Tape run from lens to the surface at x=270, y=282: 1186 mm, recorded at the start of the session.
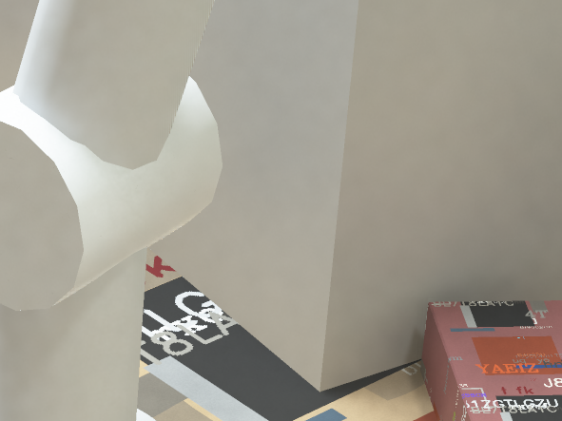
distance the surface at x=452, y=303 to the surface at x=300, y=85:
112 mm
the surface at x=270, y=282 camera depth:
1186 mm
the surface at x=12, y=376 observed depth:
1028 mm
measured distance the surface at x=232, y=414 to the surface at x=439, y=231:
109 mm
